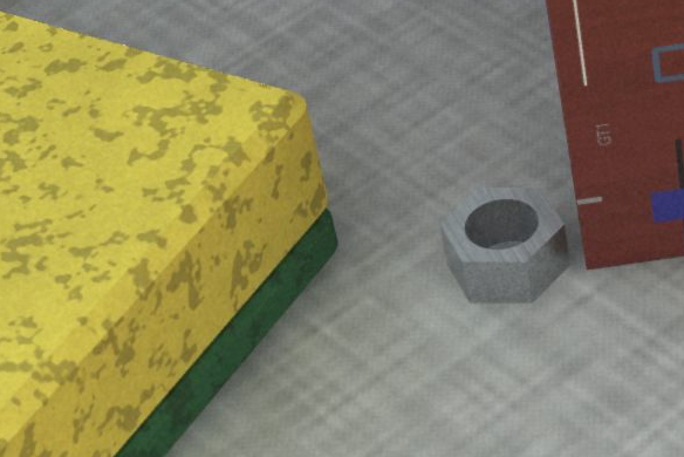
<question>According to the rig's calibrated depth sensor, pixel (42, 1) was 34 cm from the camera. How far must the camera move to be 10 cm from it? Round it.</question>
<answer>That would be 24 cm.</answer>
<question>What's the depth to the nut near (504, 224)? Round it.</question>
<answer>It's 29 cm away.</answer>
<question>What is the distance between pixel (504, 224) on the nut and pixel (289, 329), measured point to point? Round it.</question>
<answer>It comes to 3 cm.</answer>
